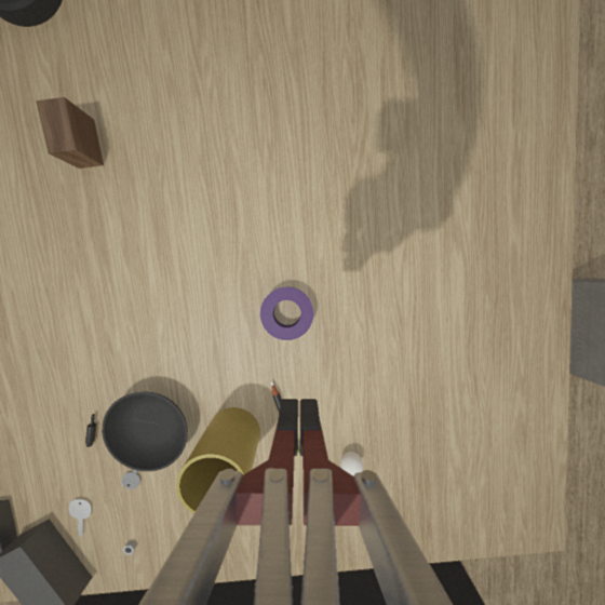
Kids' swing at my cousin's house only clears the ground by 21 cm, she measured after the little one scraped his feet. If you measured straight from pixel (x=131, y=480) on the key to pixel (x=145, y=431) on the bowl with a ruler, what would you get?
My estimate is 7.1 cm.
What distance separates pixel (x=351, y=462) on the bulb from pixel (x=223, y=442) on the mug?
Estimated: 15.7 cm.
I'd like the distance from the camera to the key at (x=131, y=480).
Estimated at 32.3 cm.
